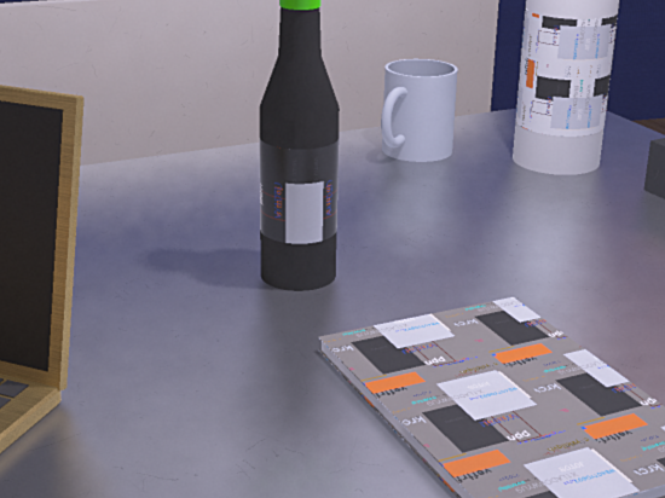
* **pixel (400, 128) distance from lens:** 45.6 inches.
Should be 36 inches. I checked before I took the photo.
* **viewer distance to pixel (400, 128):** 36 inches.
